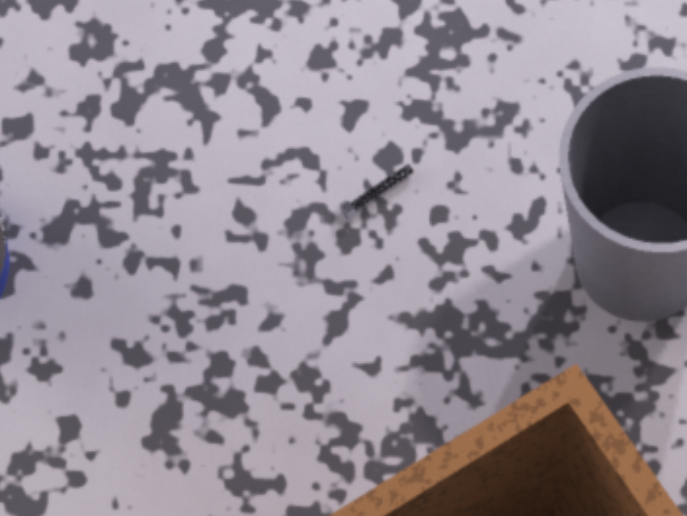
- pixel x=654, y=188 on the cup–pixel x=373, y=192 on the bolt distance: 0.1 metres
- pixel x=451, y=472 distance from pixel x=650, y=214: 0.2 metres
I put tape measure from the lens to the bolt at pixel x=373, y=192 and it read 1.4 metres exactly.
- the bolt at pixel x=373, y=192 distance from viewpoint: 1.4 metres
